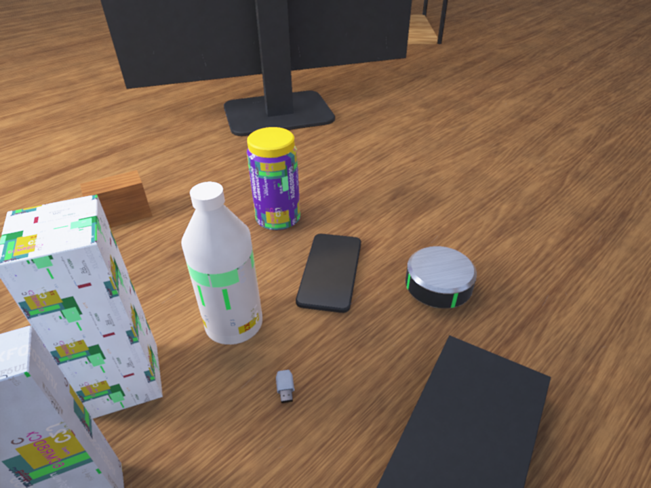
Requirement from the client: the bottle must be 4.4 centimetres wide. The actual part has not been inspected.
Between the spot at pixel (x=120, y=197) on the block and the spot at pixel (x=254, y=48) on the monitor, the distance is 41.7 centimetres.
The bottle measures 6.5 centimetres across.
